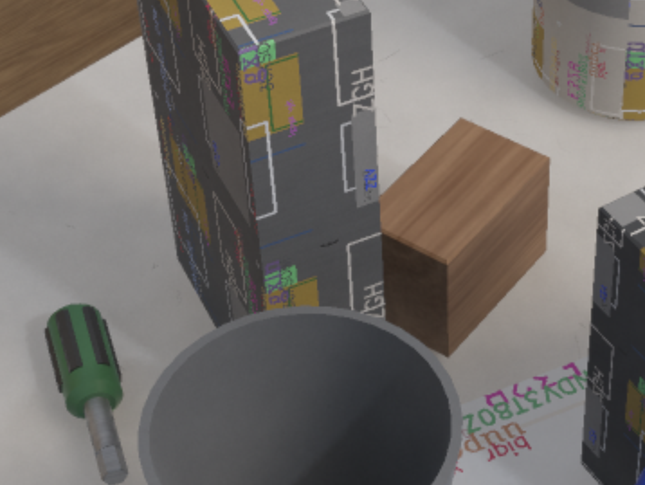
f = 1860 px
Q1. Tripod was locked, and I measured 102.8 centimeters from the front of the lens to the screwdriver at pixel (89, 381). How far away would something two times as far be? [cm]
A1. It works out to 205.6 centimeters.

